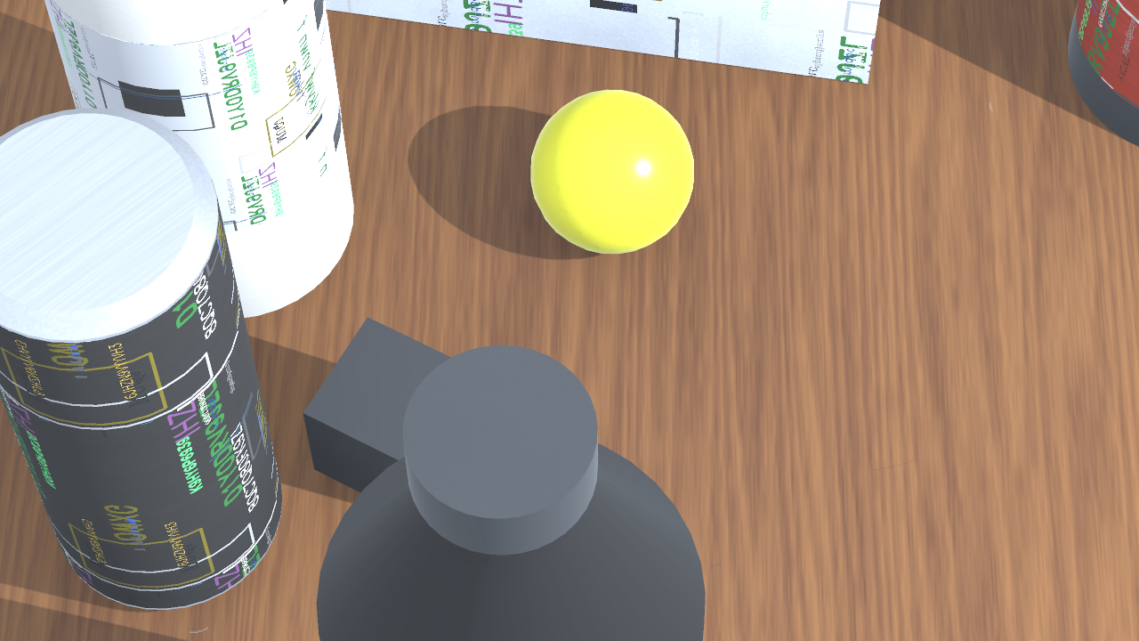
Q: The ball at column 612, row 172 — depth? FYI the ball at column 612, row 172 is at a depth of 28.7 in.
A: That's given as 28.7 in.
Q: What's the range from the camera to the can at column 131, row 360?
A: It's 23.5 in away.
